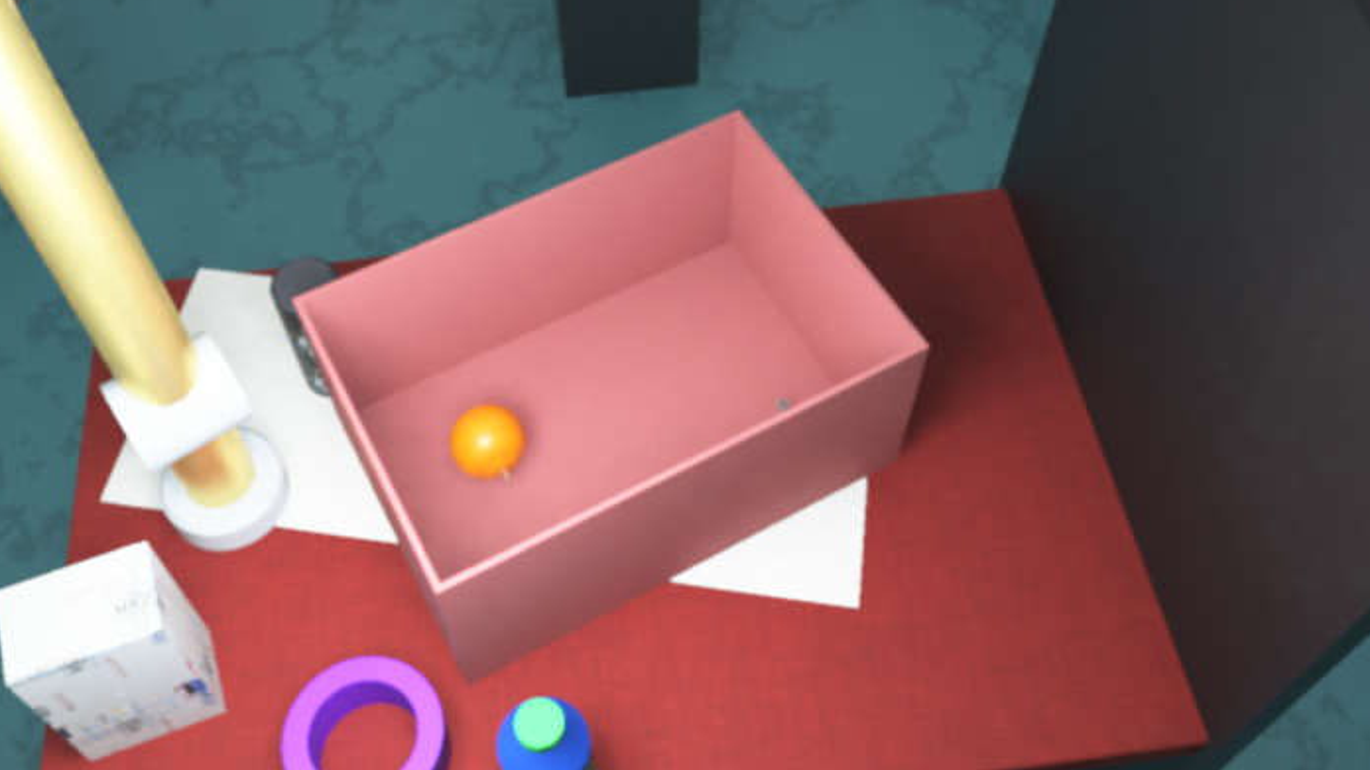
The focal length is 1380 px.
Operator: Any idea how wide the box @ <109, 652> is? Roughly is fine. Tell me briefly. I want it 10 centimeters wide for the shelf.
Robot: The box @ <109, 652> has a width of 14 centimeters.
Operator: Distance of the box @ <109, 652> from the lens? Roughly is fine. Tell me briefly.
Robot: Measured from the camera, the box @ <109, 652> is 87 centimeters away.
